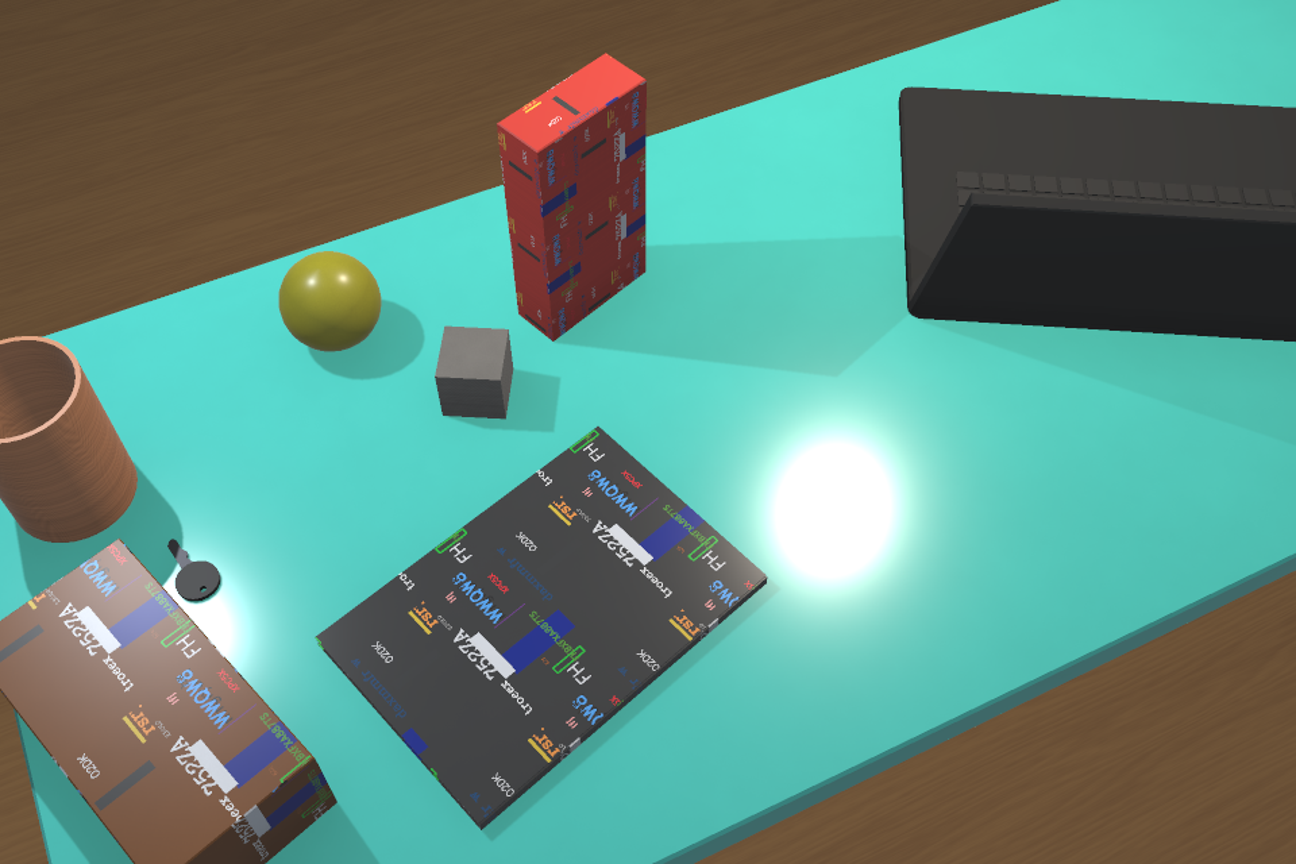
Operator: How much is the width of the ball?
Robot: 64mm.
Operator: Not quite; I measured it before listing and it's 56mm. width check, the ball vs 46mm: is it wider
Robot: Yes.
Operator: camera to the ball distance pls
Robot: 757mm.
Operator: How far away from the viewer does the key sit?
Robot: 710mm.
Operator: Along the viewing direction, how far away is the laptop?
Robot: 664mm.
